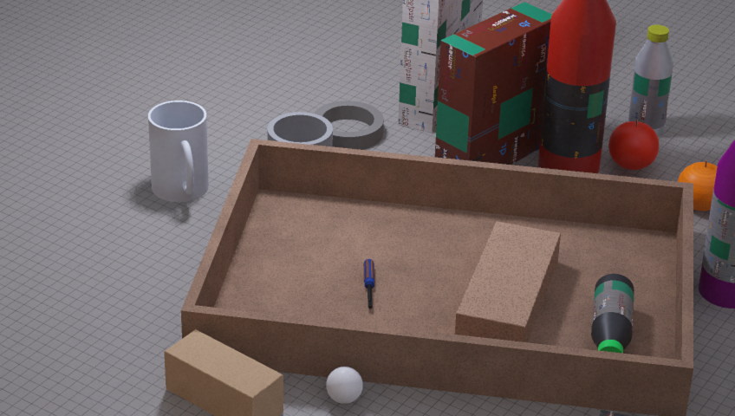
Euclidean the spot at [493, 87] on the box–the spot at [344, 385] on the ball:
0.56m
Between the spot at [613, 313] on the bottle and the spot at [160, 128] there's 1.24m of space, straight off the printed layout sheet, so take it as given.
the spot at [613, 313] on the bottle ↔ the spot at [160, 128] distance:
1.24m
